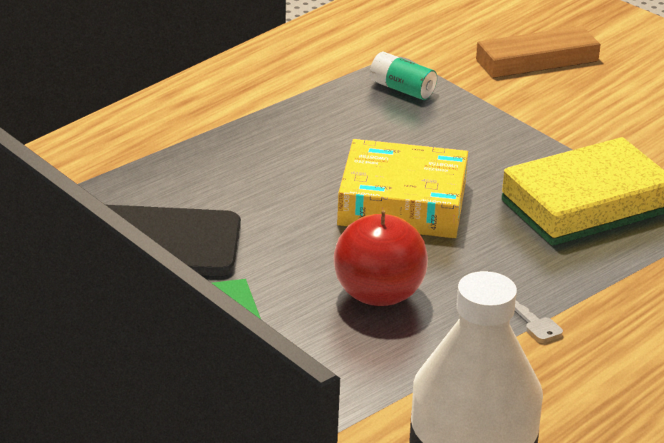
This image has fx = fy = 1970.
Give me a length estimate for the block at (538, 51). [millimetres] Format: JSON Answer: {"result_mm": 104}
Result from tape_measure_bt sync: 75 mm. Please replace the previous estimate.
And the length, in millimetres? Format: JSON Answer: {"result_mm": 75}
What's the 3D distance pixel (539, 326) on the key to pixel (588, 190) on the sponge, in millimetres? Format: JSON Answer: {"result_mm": 105}
